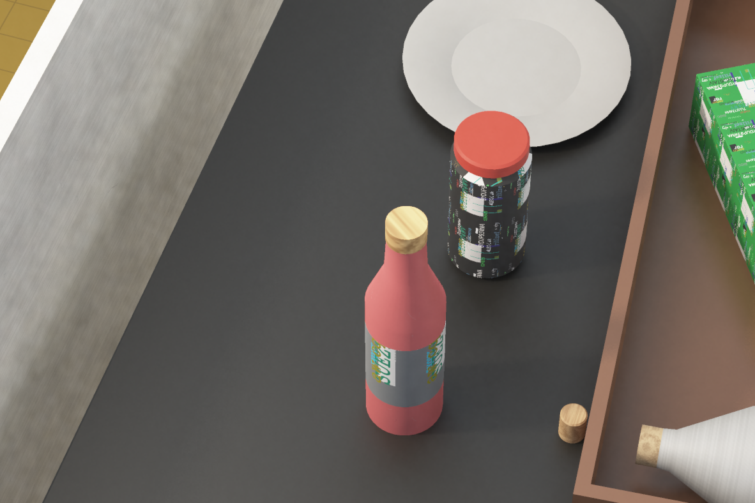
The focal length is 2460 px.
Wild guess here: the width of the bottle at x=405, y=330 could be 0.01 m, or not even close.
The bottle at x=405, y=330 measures 0.06 m across.
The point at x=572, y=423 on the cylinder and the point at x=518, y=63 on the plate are 0.38 m apart.
